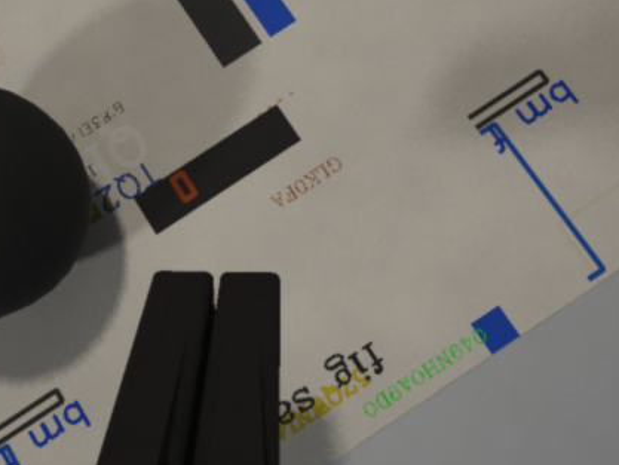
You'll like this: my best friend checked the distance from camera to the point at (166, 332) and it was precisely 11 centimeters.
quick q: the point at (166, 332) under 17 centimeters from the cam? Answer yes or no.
yes
